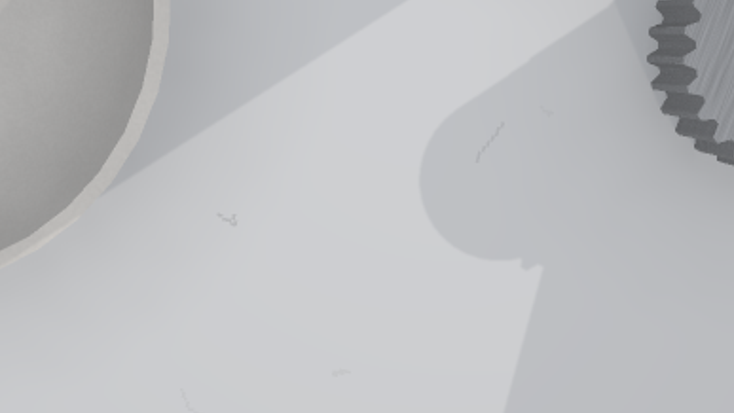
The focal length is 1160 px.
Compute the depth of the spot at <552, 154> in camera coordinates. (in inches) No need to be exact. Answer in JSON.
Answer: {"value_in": 10}
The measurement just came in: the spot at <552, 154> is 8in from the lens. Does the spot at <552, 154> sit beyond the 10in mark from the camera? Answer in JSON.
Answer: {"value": false}
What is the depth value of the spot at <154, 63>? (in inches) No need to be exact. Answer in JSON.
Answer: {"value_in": 7}
